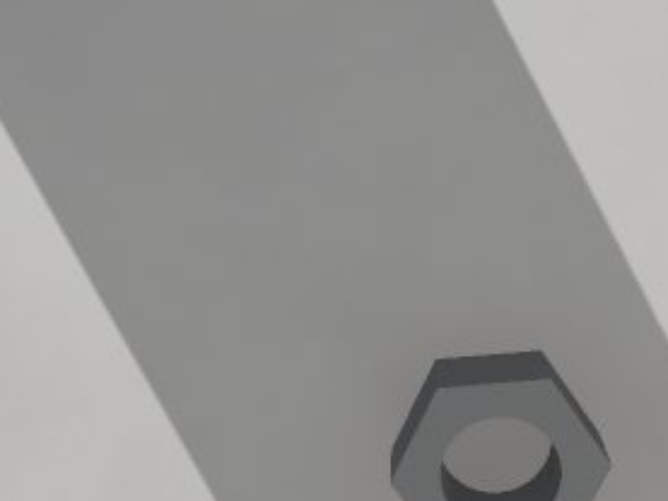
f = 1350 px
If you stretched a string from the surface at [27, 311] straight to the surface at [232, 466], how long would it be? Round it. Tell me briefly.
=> Around 5 centimeters.
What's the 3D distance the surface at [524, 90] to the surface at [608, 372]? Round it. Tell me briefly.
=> About 6 centimeters apart.
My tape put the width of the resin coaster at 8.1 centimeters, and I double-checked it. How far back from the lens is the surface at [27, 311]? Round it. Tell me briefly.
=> About 29 centimeters.
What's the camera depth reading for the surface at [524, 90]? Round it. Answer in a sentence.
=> It's roughly 27 centimeters from the lens.
